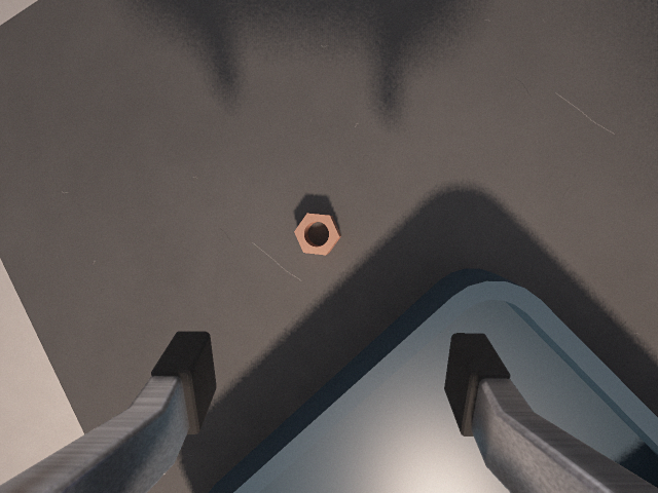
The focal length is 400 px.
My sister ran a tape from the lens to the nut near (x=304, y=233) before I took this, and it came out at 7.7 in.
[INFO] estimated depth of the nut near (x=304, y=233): 7.7 in.
